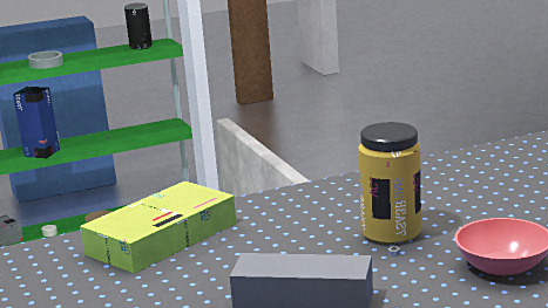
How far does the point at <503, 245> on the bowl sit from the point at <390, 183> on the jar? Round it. 6 inches.
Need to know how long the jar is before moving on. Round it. 6 inches.
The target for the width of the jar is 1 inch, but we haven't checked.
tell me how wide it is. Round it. 3 inches.
